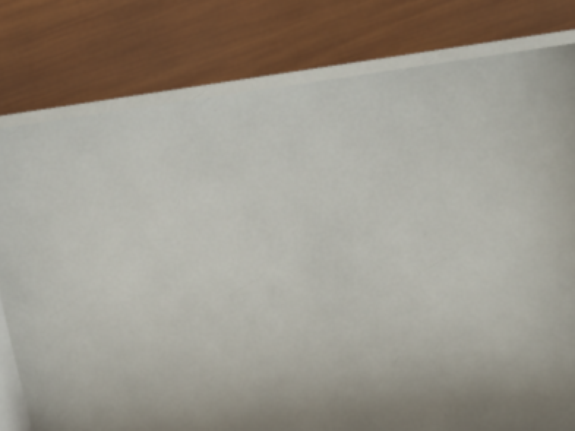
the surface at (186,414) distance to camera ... 19.5 centimeters.
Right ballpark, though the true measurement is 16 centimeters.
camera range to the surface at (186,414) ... 16 centimeters.
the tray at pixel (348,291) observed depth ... 15 centimeters.
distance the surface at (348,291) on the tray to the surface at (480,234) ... 3.1 centimeters.
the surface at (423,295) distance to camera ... 14.9 centimeters.
